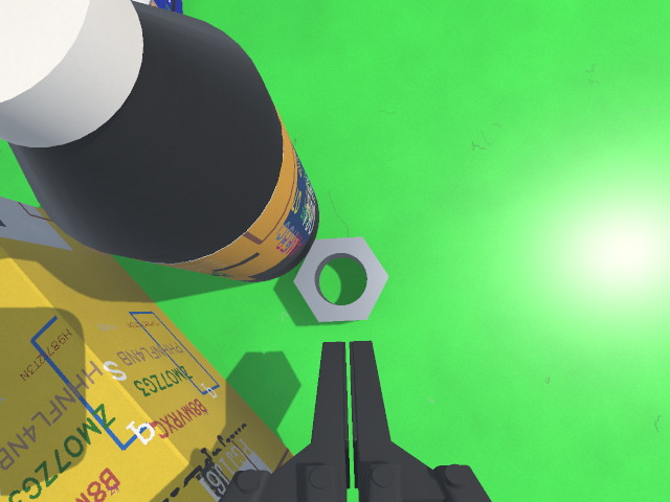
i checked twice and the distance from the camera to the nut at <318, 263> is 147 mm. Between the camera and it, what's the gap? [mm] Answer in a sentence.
Measured from the camera, the nut at <318, 263> is 147 mm away.
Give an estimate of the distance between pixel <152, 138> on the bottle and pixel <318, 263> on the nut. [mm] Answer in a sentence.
Measured point to point, pixel <152, 138> on the bottle and pixel <318, 263> on the nut are 88 mm apart.
